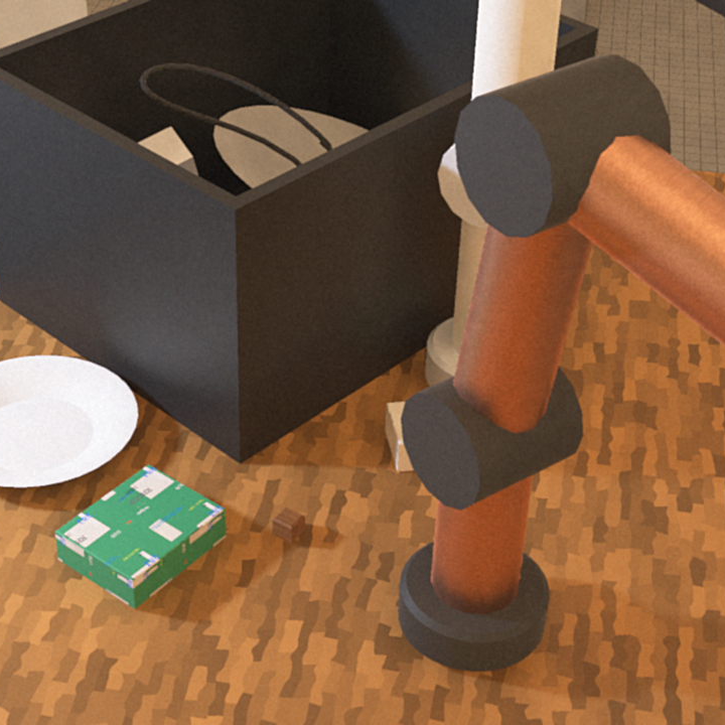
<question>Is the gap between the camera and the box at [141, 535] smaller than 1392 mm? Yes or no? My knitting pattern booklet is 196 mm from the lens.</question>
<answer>yes</answer>
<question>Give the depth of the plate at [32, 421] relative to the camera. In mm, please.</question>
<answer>The depth is 1191 mm.</answer>
